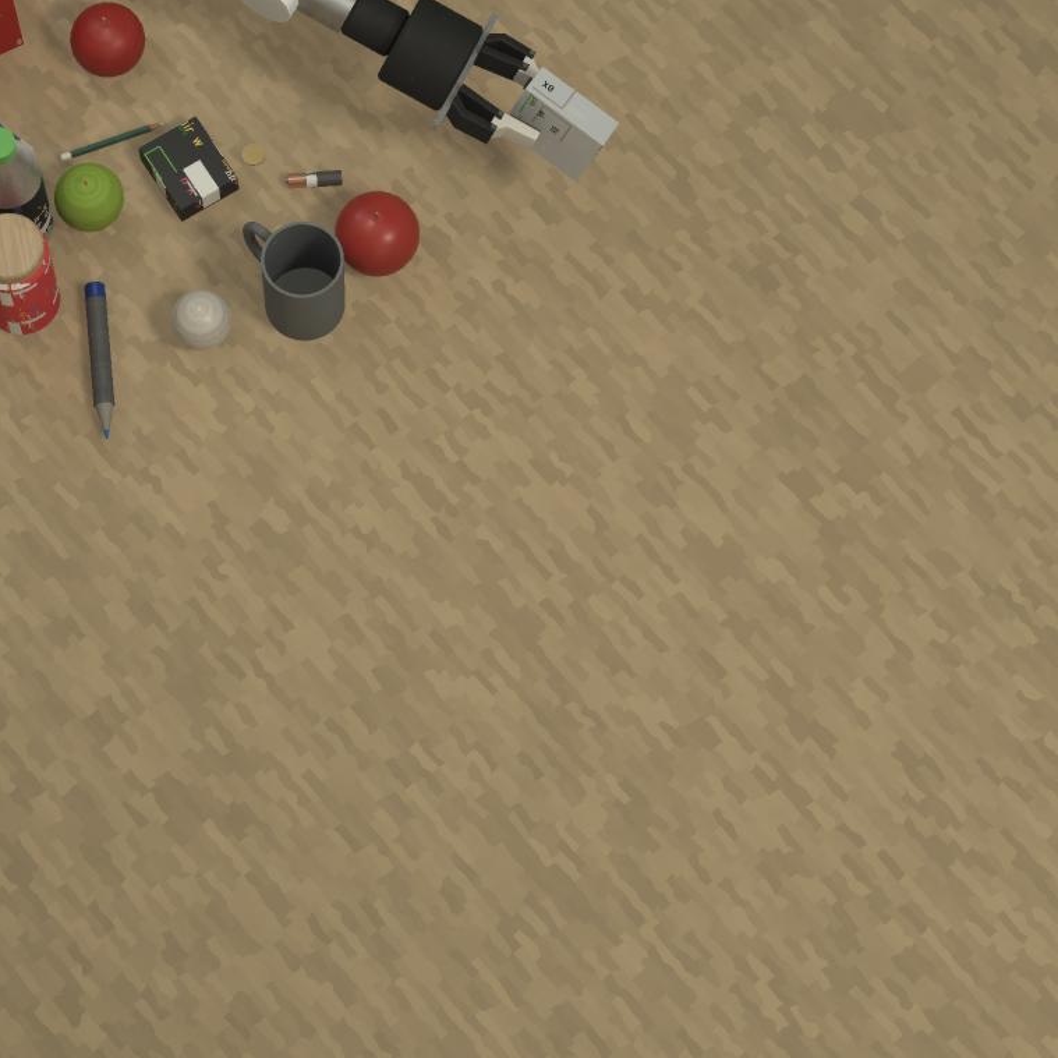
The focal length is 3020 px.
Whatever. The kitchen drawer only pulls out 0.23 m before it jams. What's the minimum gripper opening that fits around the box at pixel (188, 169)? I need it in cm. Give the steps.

Depth ≈ 275.8 cm
Edges: (159, 188), (217, 149)
Apparent size = √((217 - 159)² + (188 - 149)²) = 70 px
Physical size = depth · apparent size / focal length = 275.8 · 70 / 3020 = 6.4 cm
